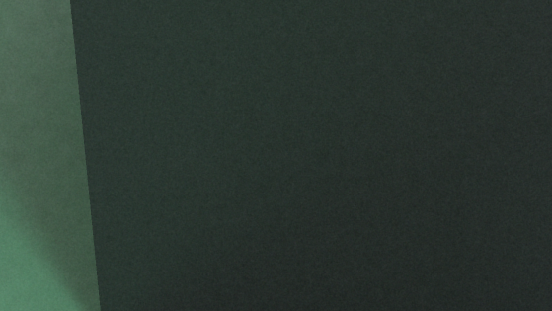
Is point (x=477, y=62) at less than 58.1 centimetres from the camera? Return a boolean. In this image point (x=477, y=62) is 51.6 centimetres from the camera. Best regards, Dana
True.
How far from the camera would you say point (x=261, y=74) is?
51.8 centimetres.
